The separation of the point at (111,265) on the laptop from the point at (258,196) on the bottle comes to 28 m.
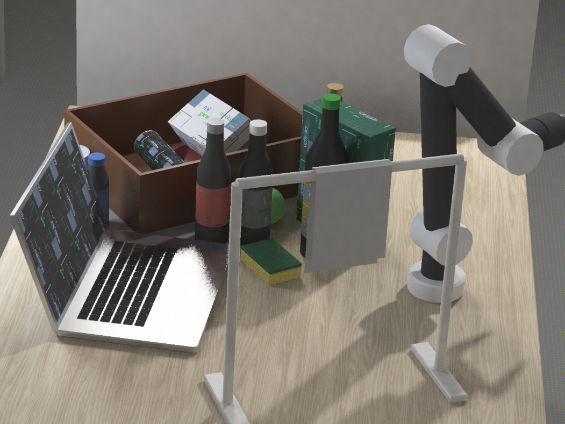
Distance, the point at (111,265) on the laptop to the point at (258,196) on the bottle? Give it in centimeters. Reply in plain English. I think there's been a mix-up: it looks like 28 centimetres, not 28 m.
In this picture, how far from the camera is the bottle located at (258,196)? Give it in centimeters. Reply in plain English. 312 centimetres, roughly.
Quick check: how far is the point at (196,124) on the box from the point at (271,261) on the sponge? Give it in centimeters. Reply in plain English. approx 39 centimetres
